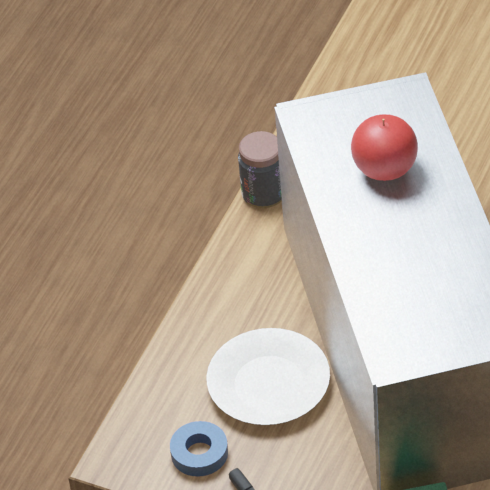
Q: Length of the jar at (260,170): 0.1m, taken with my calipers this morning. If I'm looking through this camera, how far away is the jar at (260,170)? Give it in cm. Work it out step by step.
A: Actual size ≈ 10.0 cm (as stated)
Opposite edges: (256, 132), (262, 207)
Size in pixels = sqrt((262 - 256)^2 + (207 - 132)^2) = 75 px
Focal length ≈ 2390 px
Distance = focal length * actual size / size in pixels = 2390 * 10.0 / 75 = 318.7 cm
